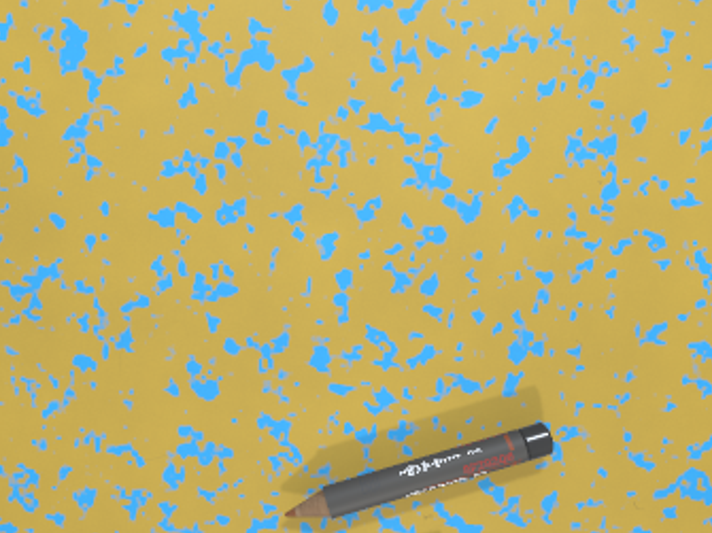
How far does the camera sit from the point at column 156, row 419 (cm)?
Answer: 22.6 cm
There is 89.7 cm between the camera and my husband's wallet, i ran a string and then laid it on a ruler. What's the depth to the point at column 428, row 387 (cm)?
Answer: 23.3 cm
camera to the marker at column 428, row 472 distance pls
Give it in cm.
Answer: 22.2 cm
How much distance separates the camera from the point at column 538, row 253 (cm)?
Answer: 23.7 cm
